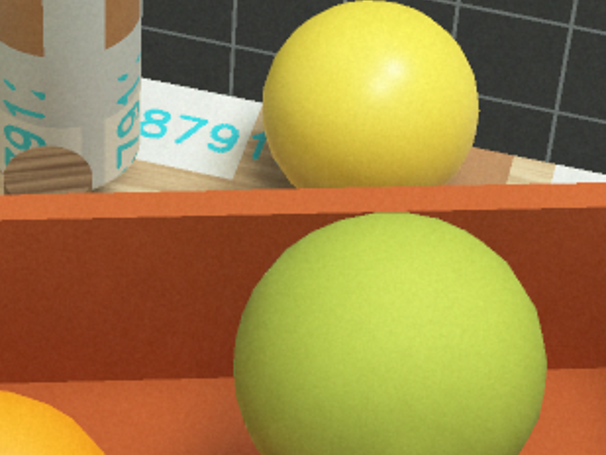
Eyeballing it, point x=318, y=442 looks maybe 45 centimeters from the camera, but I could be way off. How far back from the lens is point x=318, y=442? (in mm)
617 mm
